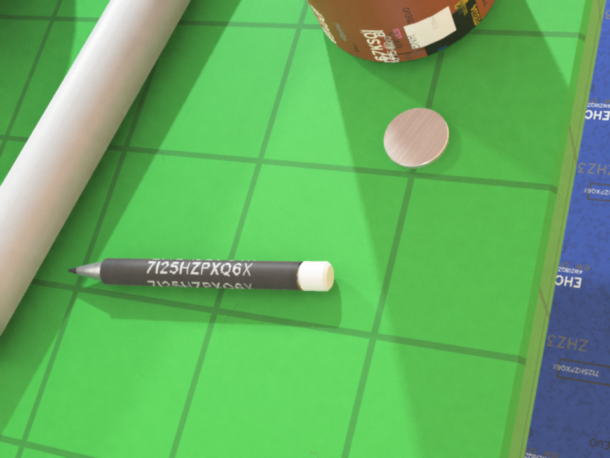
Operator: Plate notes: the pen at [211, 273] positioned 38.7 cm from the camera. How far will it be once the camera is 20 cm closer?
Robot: 18.7 cm.
